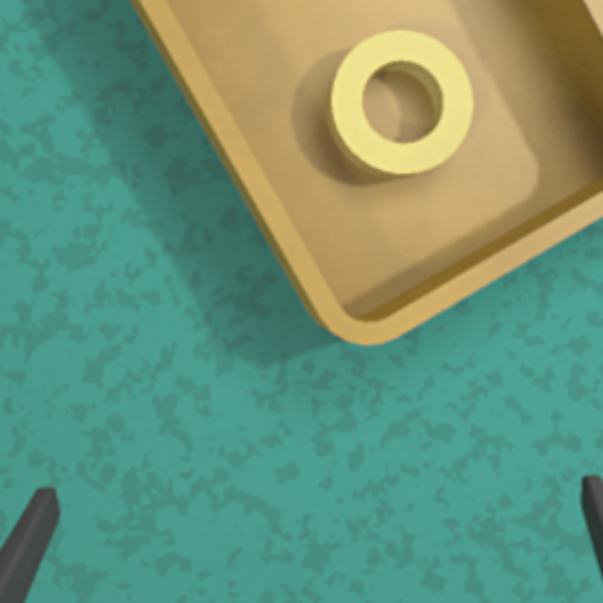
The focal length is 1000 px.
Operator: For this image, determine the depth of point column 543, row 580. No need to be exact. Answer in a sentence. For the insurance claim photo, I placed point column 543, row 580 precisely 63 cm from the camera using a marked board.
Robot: You said it's 63 cm.
